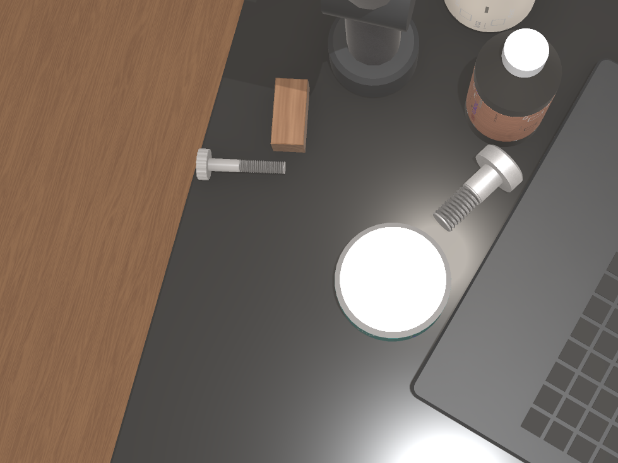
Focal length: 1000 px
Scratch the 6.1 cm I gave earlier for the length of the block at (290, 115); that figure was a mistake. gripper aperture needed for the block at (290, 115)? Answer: ~2.7 cm
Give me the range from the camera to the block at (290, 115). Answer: ~76.3 cm
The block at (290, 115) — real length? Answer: ~5.6 cm
